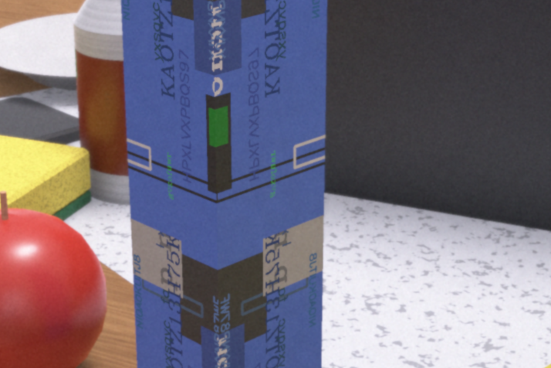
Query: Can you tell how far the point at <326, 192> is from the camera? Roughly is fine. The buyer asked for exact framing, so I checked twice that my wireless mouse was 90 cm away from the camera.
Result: The depth at the point at <326, 192> is 66 cm.
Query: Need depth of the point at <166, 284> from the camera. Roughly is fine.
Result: Measured from the camera, the point at <166, 284> is 40 cm away.
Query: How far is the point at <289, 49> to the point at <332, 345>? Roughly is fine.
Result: Measured in 3D, the distance from the point at <289, 49> to the point at <332, 345> is 17 cm.
